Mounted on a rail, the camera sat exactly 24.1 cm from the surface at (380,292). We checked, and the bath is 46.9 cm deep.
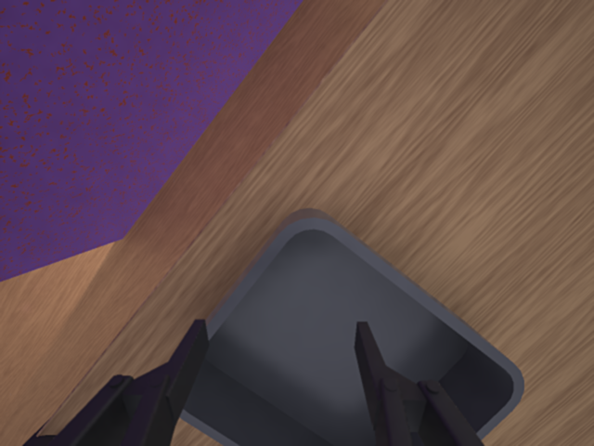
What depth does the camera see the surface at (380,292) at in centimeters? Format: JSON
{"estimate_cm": 24.1}
